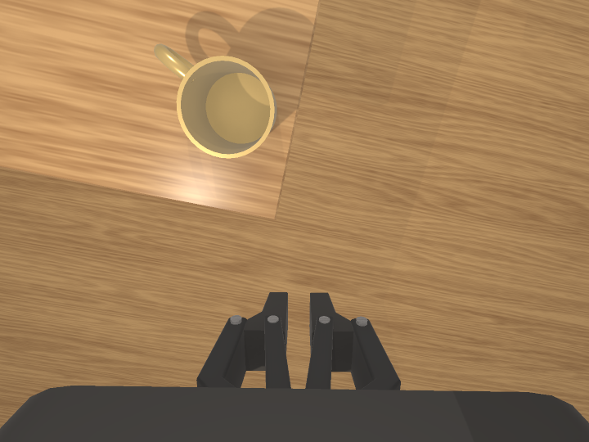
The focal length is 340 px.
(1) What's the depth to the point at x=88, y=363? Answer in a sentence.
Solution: The distance between the lens and the point at x=88, y=363 is 131.1 cm.
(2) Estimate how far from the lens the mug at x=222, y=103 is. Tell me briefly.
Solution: The camera depth at the mug at x=222, y=103 is 31.5 cm.
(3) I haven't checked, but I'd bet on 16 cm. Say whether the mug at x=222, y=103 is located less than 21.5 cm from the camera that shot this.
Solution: No
